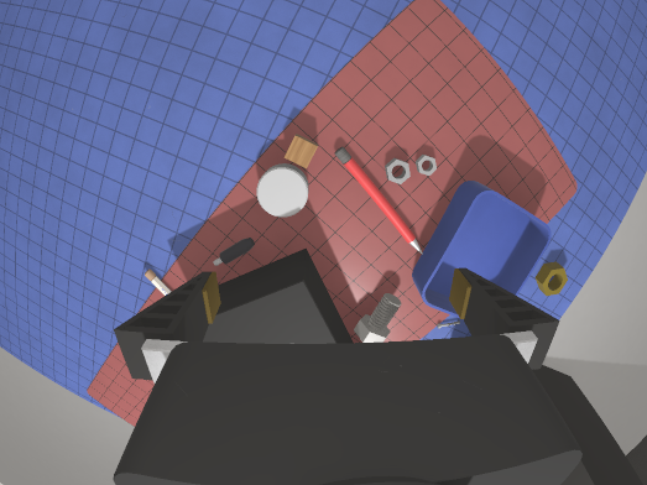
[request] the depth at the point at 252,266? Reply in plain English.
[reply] The distance from the camera to the point at 252,266 is 33.4 centimetres.
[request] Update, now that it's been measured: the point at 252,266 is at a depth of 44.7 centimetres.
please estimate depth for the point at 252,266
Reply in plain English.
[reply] The depth of the point at 252,266 is 44.7 centimetres.
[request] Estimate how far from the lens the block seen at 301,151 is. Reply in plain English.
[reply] The camera sees the block seen at 301,151 at a depth of 36.8 centimetres.
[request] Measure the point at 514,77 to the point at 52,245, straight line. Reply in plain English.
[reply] From the point at 514,77 to the point at 52,245 it is 68.6 centimetres.
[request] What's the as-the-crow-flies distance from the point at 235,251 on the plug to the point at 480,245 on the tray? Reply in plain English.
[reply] The distance from the point at 235,251 on the plug to the point at 480,245 on the tray is 31.5 centimetres.
